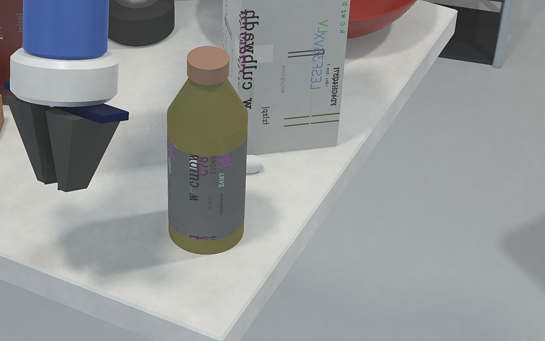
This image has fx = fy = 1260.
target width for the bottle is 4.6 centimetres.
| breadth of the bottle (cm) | 5.8 |
